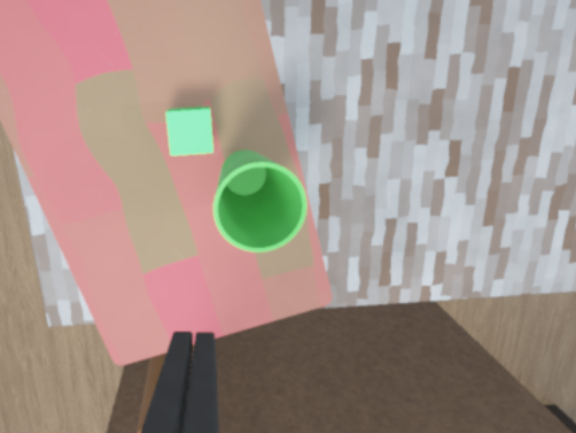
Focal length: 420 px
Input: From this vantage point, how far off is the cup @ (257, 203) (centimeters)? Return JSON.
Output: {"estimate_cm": 39}
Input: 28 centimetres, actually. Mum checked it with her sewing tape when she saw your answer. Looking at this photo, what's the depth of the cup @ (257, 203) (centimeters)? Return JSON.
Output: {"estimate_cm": 28}
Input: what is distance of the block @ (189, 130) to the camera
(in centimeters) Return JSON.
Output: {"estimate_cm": 25}
